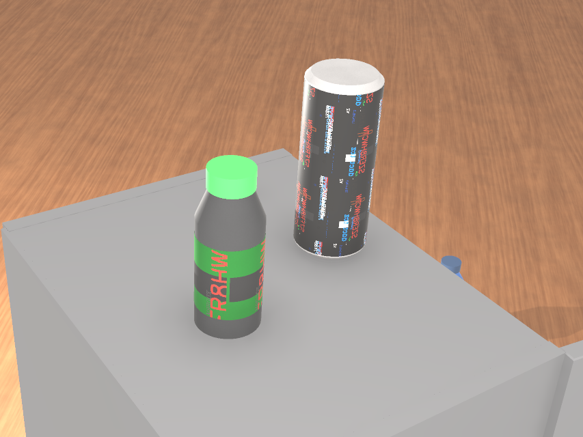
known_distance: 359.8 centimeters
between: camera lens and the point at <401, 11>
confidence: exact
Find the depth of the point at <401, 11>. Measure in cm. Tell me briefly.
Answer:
No need to estimate: it's 359.8 centimetres.
